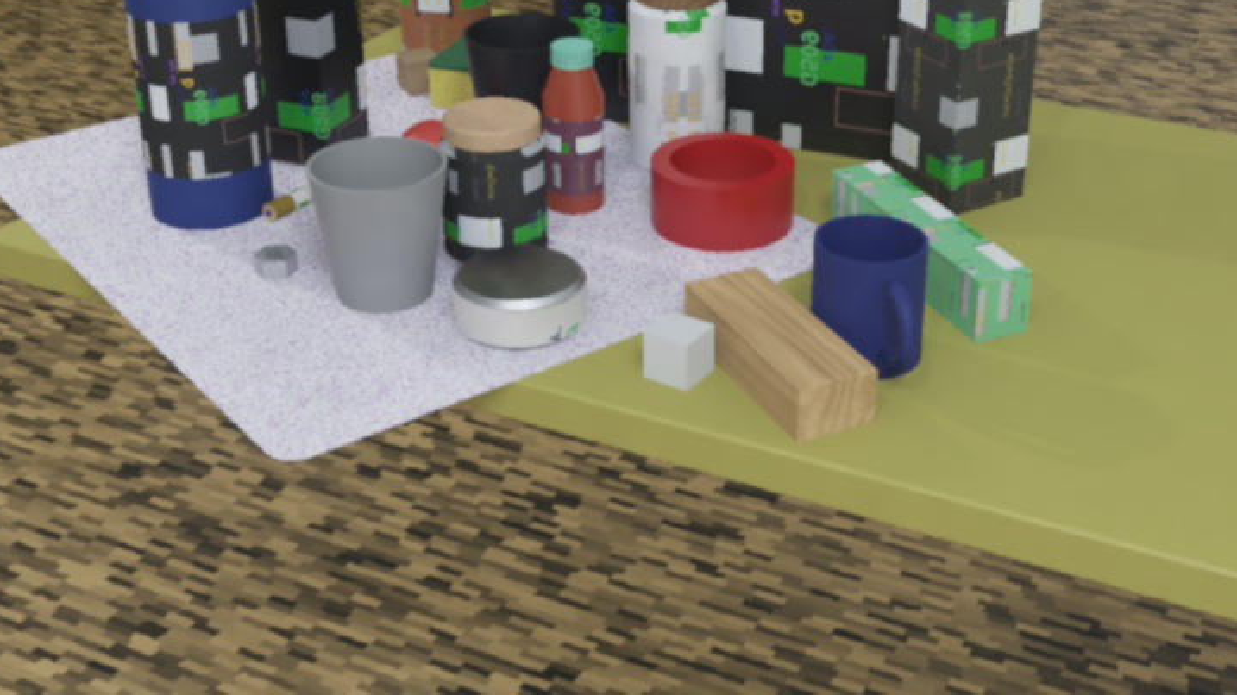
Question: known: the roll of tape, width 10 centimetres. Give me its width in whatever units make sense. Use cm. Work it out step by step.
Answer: Physical span ≈ 10.0 cm, as given
Answer: 10.0 cm
